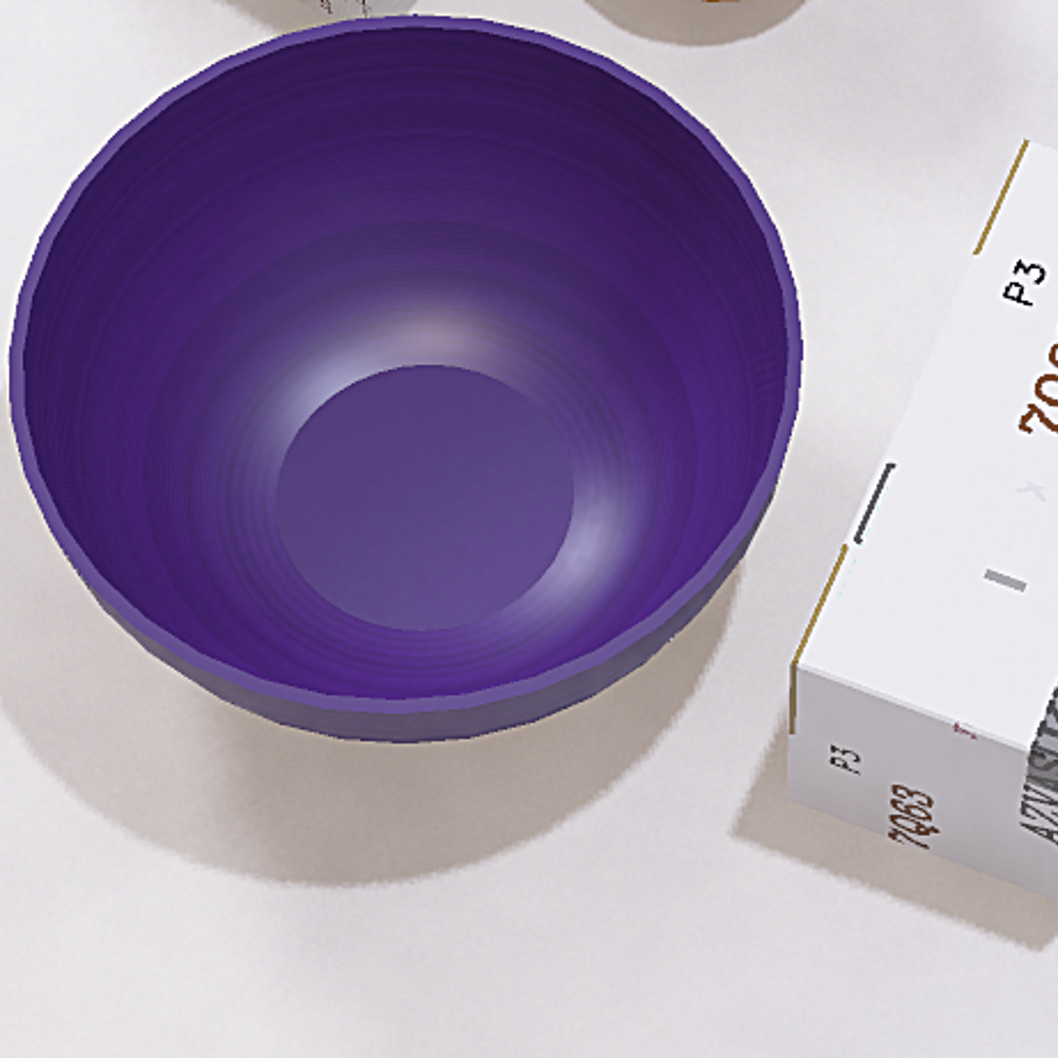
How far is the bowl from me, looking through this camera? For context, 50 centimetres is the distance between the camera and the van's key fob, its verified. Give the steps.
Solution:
True size: about 16.2 cm
Edges: (137, 642), (676, 103)
Size in pixels = sqrt((676 - 137)^2 + (642 - 103)^2) = 762 px
Focal length: about 4770 px
Depth = focal length * true size / size in pixels = 4770 * 16.2 / 762 = 101.4 cm
